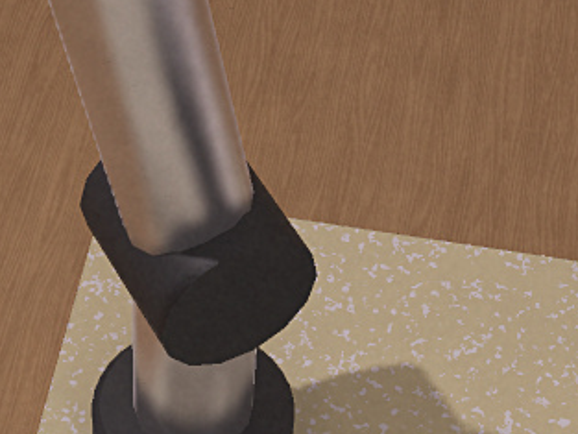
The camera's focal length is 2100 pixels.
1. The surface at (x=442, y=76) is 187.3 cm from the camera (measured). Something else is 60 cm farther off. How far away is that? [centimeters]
247.3 cm
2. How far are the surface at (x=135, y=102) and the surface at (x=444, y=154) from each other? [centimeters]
approximately 113.1 cm
